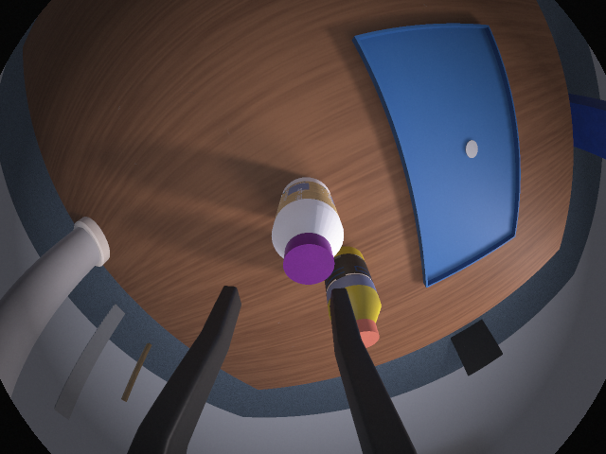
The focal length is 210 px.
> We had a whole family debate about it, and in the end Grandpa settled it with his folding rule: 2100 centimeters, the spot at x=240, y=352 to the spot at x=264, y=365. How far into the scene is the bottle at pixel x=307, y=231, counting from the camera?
Around 12.7 centimeters.
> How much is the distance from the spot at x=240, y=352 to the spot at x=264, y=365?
I think there's been a mix-up: it looks like 6.9 centimeters, not 2100 centimeters.
